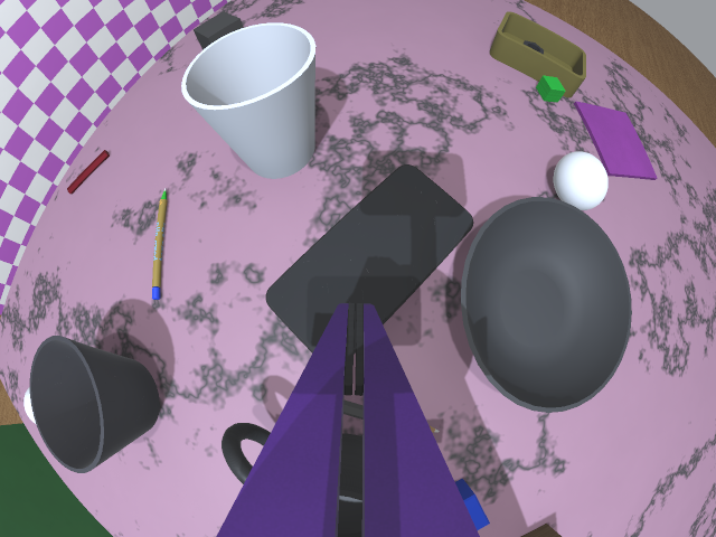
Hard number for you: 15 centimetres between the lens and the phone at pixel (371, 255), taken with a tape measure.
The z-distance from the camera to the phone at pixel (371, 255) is 15 centimetres.
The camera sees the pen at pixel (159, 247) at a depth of 15 centimetres.
